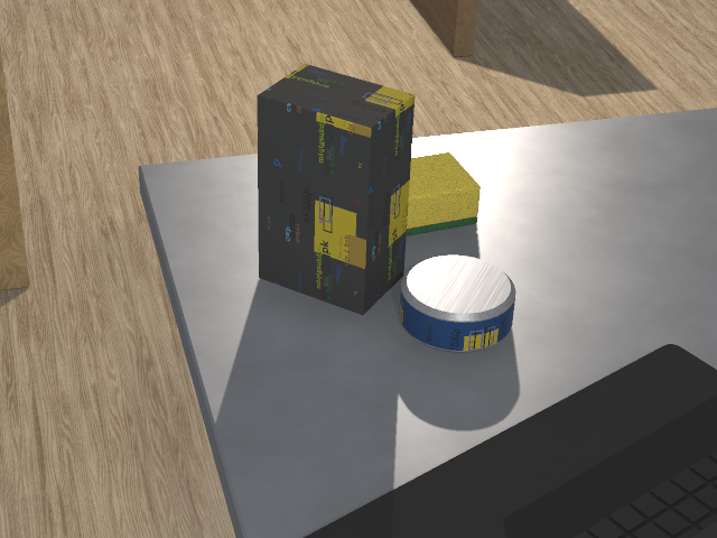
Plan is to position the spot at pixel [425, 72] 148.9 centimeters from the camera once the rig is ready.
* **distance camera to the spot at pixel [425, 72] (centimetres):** 324.3
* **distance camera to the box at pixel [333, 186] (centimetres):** 97.6
